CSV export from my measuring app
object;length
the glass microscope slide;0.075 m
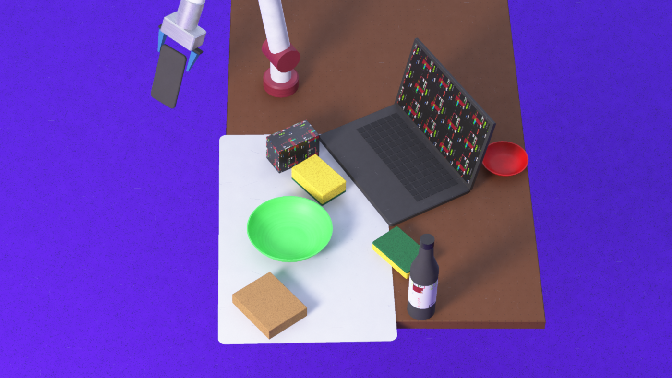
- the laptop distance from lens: 4.19 m
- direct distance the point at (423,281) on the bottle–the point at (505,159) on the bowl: 0.54 m
